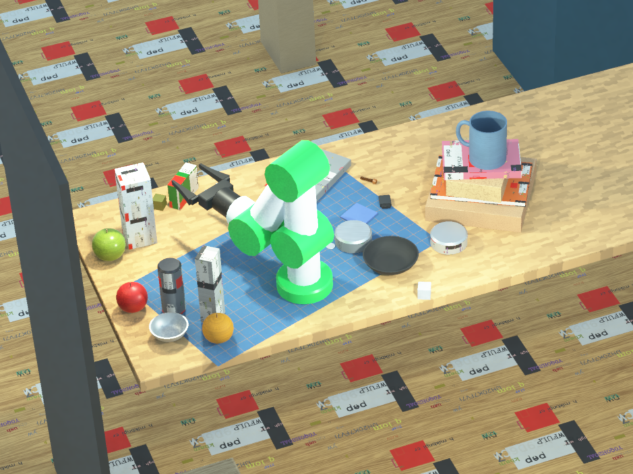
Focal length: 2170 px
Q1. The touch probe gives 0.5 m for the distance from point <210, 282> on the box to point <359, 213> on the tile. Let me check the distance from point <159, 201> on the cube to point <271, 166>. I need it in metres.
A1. 0.53 m

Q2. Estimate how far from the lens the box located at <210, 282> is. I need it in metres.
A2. 4.65 m

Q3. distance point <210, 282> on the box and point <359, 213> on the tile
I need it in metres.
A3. 0.5 m

